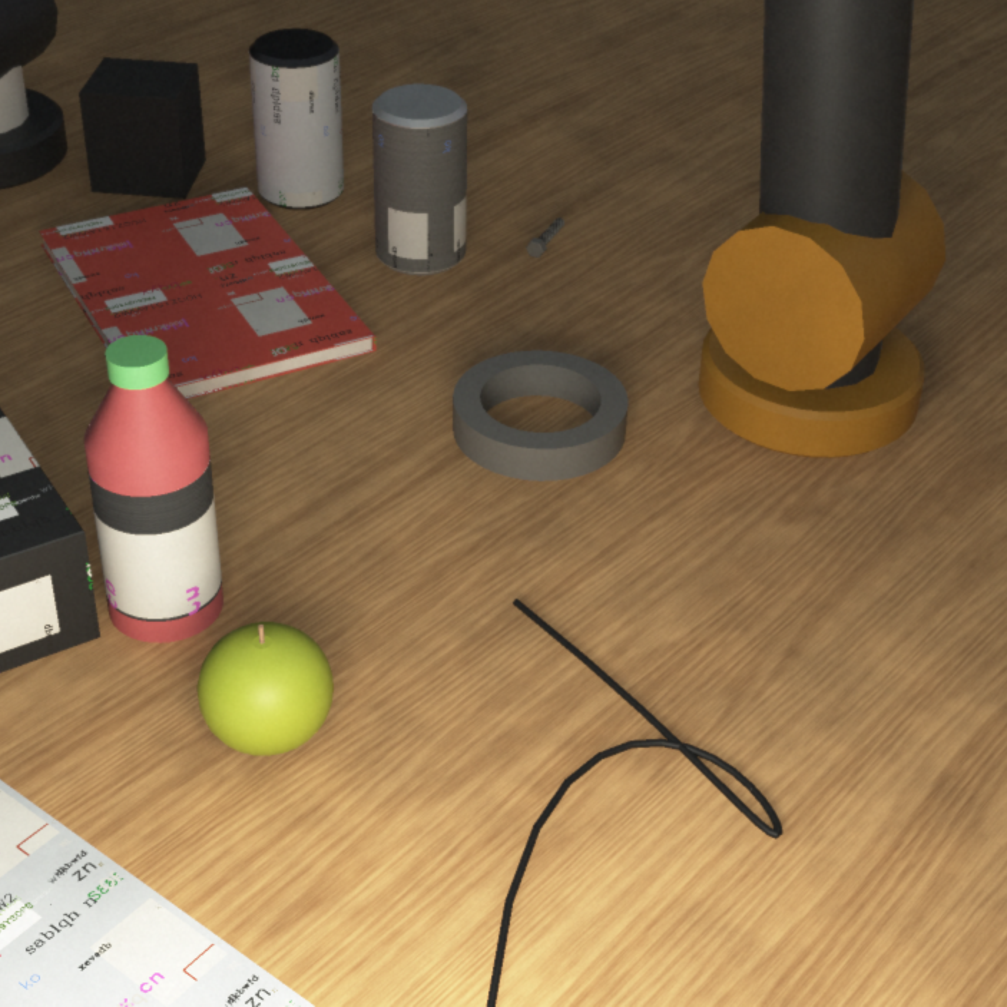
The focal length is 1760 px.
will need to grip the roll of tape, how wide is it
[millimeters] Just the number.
107
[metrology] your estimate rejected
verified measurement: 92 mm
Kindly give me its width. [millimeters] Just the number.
92
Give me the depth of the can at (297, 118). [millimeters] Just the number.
1112
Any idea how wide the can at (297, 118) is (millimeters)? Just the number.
55
